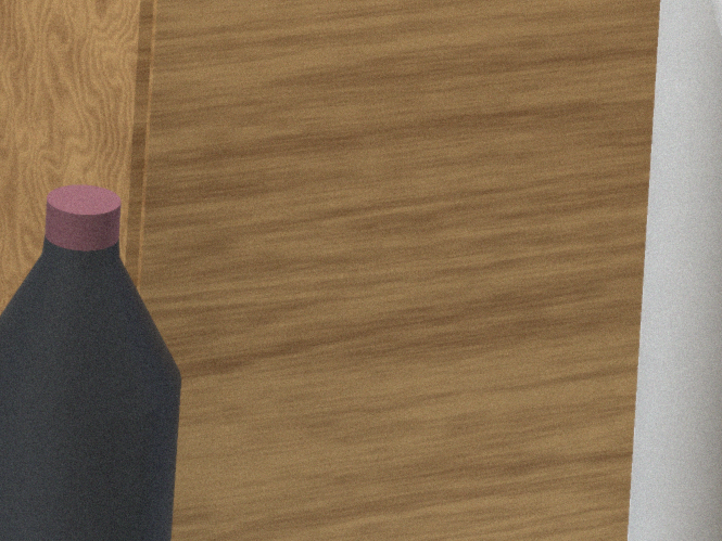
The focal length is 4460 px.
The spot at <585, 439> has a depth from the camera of 2.08m.
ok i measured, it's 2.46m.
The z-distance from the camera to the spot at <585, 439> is 2.46m.
